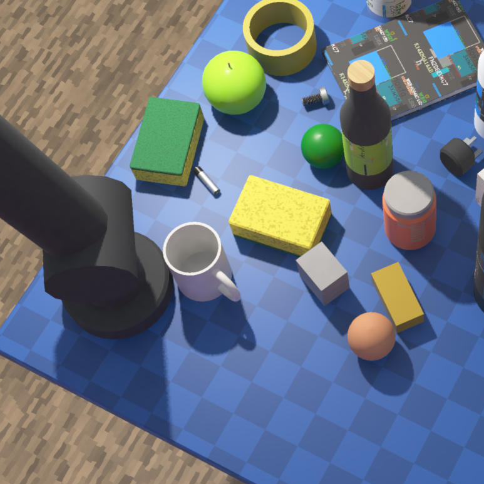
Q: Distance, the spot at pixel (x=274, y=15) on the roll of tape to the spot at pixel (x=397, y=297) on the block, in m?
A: 0.44
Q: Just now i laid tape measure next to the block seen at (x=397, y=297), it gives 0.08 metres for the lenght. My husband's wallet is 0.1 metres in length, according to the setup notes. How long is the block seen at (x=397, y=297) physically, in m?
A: 0.08
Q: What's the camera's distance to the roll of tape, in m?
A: 1.62
